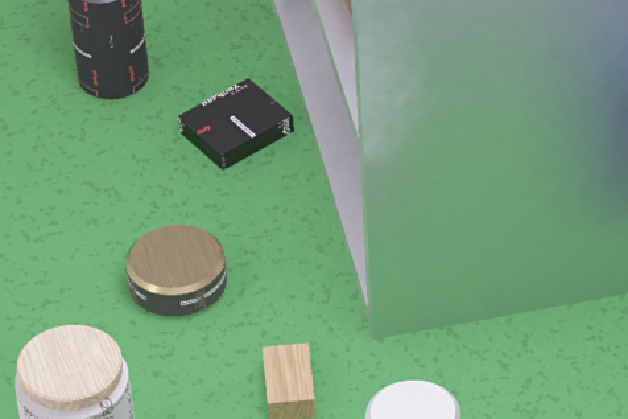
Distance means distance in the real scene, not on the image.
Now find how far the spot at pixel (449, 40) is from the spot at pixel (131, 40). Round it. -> I'd say 0.5 meters.
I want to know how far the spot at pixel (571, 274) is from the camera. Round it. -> The depth is 2.7 meters.
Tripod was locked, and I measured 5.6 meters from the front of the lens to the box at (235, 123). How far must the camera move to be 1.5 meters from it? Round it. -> That comes to 4.1 meters.
